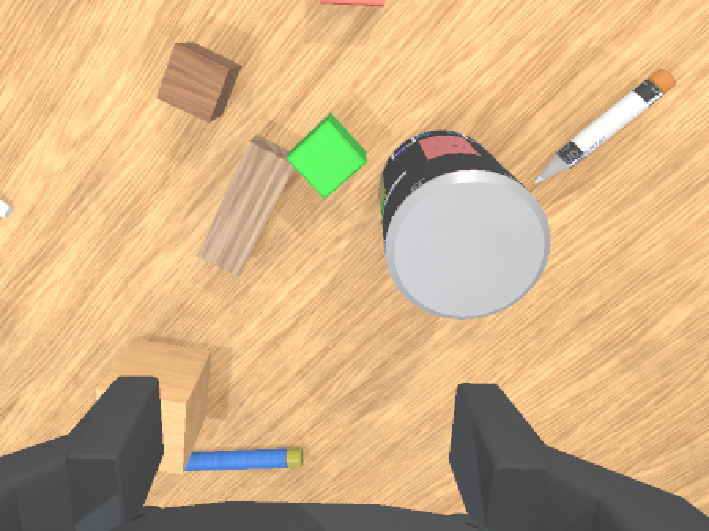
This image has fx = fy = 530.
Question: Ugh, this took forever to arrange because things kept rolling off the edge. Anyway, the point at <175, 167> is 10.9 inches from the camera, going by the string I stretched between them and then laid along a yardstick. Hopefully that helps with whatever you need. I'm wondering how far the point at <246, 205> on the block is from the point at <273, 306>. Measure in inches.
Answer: ~2.8 inches

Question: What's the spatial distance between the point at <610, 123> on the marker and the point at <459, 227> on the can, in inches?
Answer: ~4.5 inches

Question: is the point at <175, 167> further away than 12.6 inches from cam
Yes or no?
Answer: no

